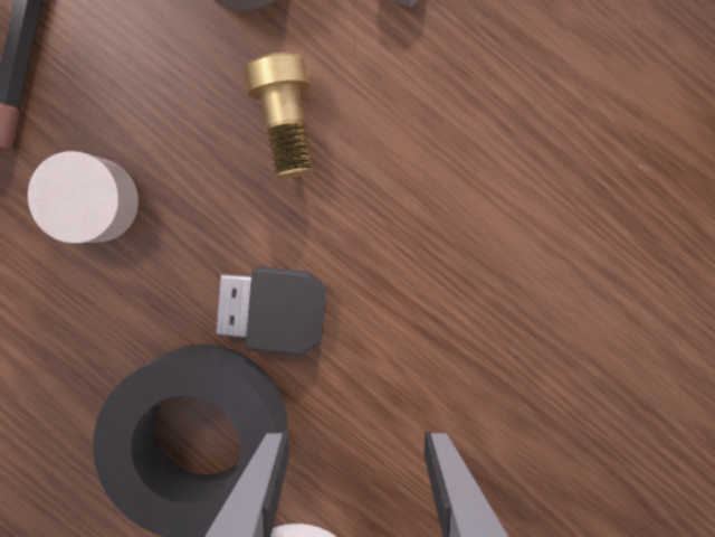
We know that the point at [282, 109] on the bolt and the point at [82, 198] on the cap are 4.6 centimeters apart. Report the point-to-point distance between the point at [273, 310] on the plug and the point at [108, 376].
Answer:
4.3 centimeters
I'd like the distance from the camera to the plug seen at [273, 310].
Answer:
11.9 centimeters
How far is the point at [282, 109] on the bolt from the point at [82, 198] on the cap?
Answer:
4.6 centimeters
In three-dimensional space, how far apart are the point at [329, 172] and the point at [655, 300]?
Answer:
8 centimeters
